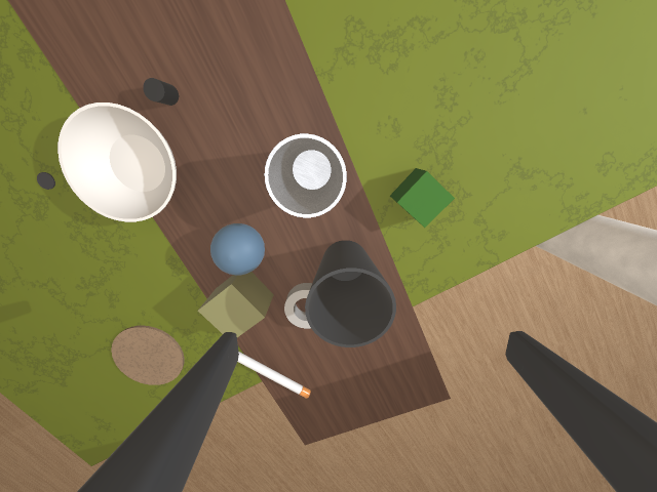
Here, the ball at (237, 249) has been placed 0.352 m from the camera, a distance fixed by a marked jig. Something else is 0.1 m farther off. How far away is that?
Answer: That would be 0.452 m.
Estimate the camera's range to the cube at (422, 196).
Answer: The z-distance from the camera to the cube at (422, 196) is 0.346 m.
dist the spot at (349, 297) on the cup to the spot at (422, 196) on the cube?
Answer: The direct distance between the spot at (349, 297) on the cup and the spot at (422, 196) on the cube works out to 0.161 m.
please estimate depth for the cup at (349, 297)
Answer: Seen from the camera, the cup at (349, 297) lies at a depth of 0.392 m.
